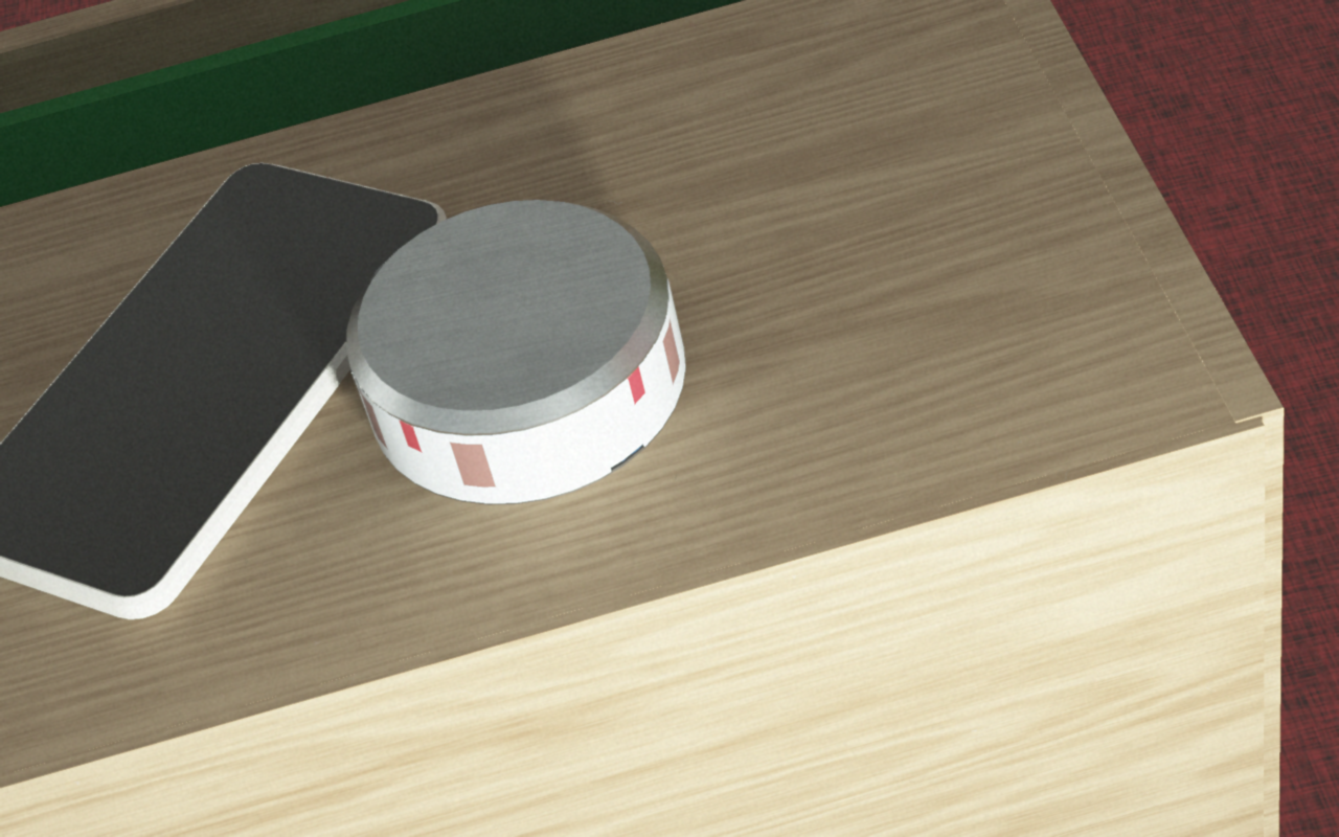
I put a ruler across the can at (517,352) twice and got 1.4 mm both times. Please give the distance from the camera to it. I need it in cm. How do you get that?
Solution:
1.4 mm can't be right, so I'll go by the picture.
Real size ~ 8.3 cm
Edges: (360, 397), (673, 307)
Size in pixels = sqrt((673 - 360)**2 + (397 - 307)**2) = 326 px
Focal length ~ 2580 px
Distance from the camera = focal length * real size / size in pixels = 2580 * 8.3 / 326 = 65.7 cm
